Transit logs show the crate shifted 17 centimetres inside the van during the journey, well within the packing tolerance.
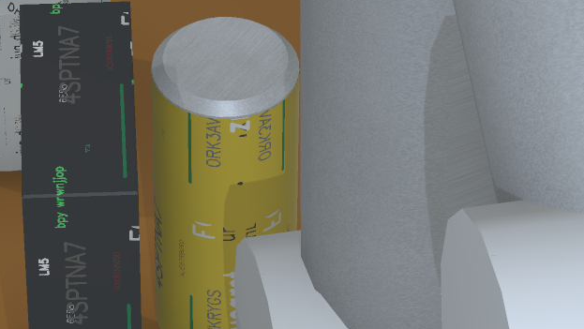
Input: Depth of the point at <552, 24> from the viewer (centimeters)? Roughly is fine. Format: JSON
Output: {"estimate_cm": 96}
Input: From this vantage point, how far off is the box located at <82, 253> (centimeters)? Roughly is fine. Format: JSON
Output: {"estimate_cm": 129}
